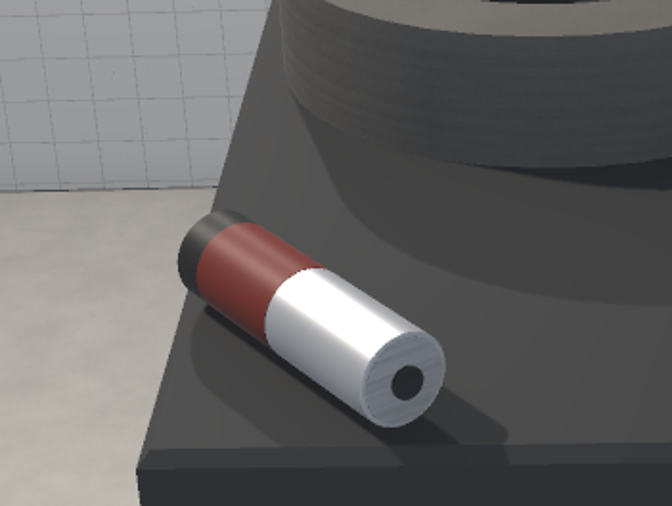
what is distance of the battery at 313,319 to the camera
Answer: about 29.9 cm
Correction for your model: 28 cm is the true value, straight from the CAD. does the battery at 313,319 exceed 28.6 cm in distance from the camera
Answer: no
